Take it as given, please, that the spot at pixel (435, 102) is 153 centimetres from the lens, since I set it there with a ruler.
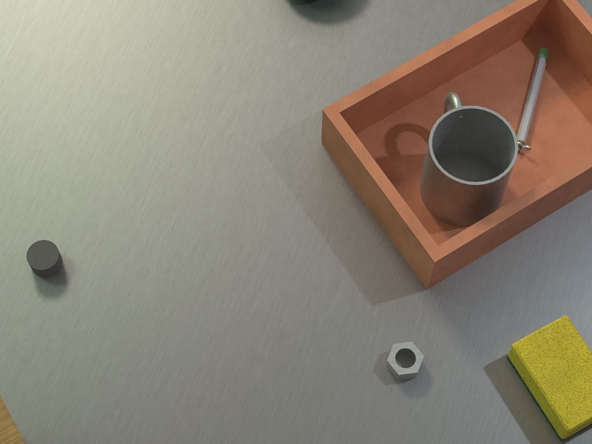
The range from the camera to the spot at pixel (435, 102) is 153 centimetres.
